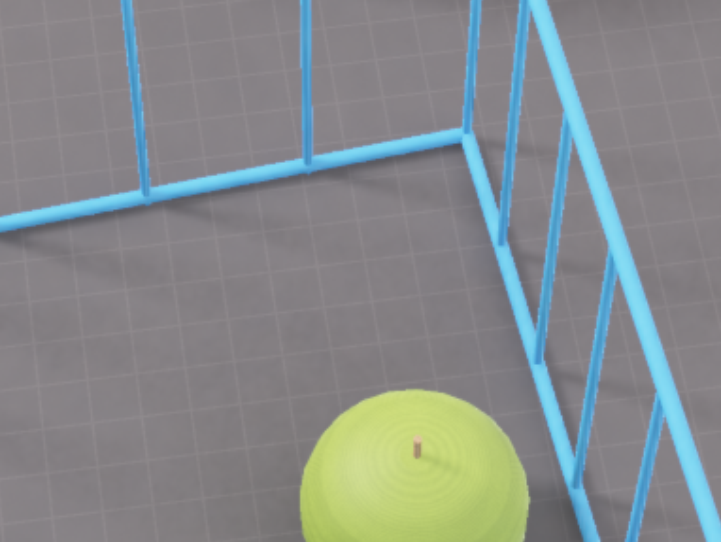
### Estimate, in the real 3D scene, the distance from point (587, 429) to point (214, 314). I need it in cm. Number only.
14.2

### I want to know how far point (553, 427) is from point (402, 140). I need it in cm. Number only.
11.9

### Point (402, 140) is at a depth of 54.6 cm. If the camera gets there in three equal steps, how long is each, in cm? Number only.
18.2

